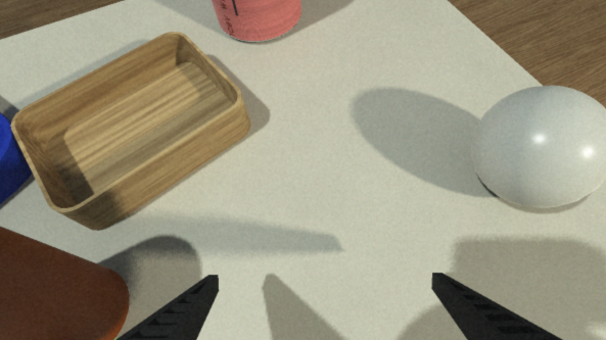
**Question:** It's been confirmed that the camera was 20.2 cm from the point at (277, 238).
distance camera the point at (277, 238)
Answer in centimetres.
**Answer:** The depth is 20.2 cm.

